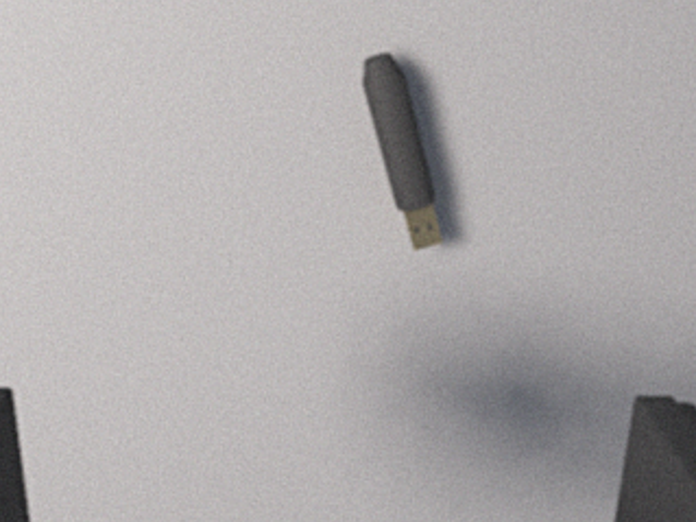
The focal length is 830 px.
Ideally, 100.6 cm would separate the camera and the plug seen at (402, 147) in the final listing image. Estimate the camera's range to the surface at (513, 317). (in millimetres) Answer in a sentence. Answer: The surface at (513, 317) sits about 242 millimetres away.
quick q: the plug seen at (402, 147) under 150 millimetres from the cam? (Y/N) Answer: N
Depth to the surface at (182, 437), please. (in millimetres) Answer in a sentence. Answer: The depth is 251 millimetres.
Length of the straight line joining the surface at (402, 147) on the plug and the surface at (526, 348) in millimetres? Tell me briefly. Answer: Around 77 millimetres.
